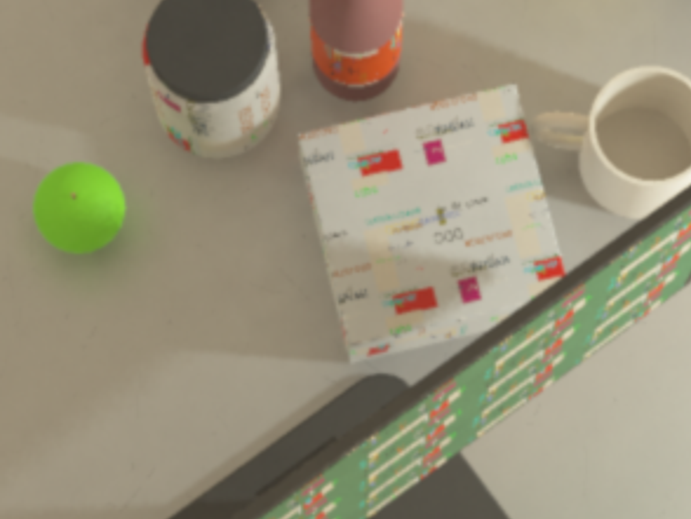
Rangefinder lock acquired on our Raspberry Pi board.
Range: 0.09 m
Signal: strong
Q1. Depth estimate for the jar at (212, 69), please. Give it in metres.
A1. Roughly 1.76 m

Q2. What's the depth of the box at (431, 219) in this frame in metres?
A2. Roughly 1.82 m

